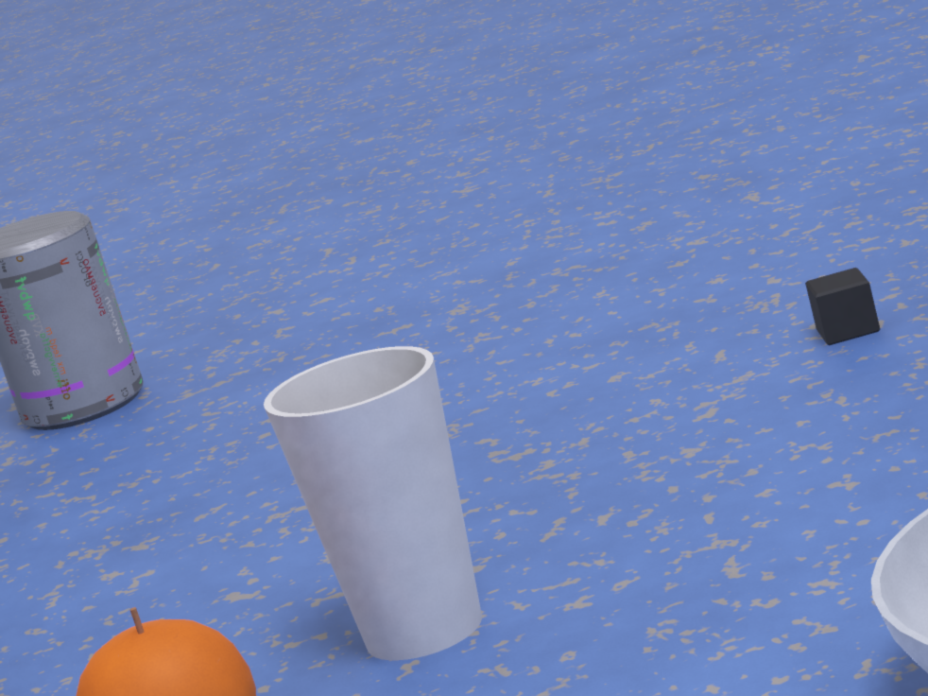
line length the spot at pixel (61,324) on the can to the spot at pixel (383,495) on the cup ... 50 centimetres.
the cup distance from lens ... 103 centimetres.
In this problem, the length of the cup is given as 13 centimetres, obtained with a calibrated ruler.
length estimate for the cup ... 13 centimetres.
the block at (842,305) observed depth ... 132 centimetres.
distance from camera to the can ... 150 centimetres.
